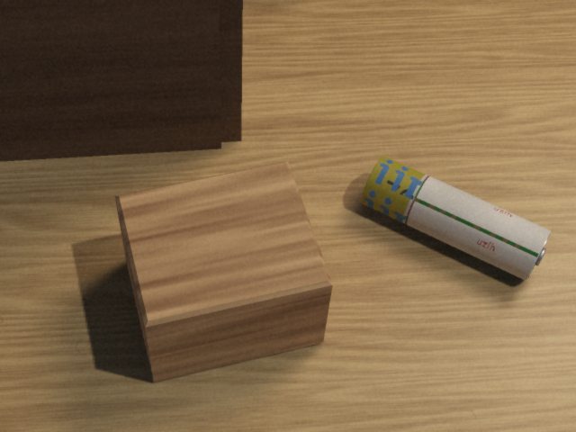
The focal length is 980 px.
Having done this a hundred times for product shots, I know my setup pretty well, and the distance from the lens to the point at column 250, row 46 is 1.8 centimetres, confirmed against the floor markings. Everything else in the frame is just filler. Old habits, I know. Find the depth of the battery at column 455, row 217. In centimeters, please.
37.1 centimetres
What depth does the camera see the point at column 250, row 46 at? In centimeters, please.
1.8 centimetres can't be right. It looks like about 44.3 centimetres.
